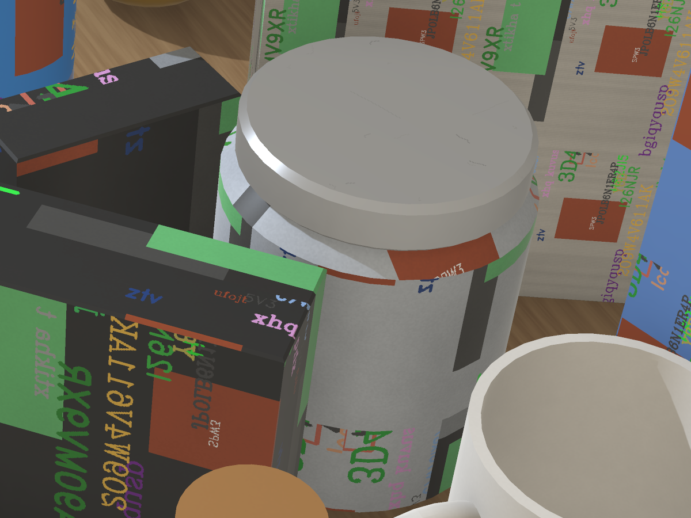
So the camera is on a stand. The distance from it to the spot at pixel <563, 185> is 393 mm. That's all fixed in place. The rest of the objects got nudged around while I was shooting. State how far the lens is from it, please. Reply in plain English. 393 mm.
